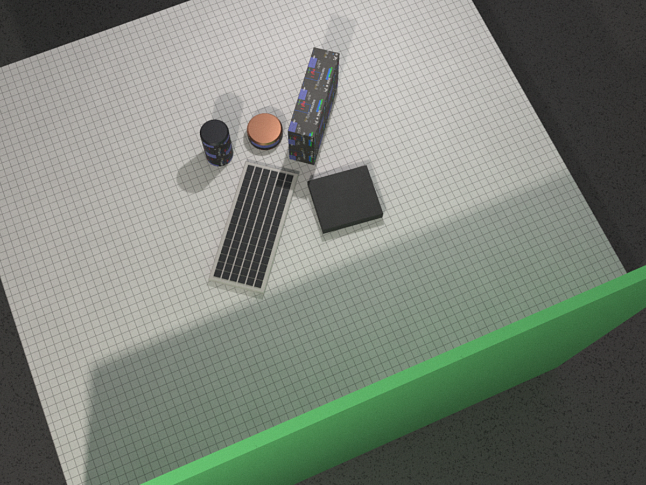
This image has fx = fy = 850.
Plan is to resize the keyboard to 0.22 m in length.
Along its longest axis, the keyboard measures 0.3 m.
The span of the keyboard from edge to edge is 0.13 m.
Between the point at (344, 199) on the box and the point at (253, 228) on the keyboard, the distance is 0.22 m.
